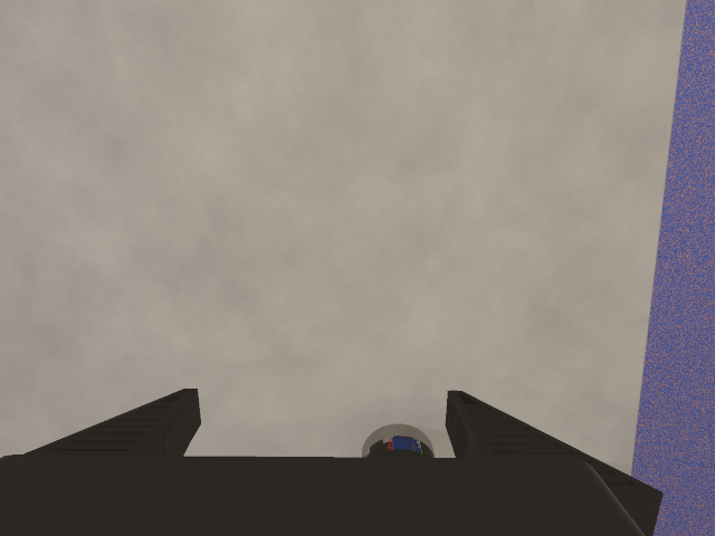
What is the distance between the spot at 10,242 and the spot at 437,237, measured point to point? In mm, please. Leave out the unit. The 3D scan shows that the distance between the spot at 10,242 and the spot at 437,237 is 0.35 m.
350
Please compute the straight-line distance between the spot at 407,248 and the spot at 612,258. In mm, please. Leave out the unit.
166
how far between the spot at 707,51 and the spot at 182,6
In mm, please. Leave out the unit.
1216
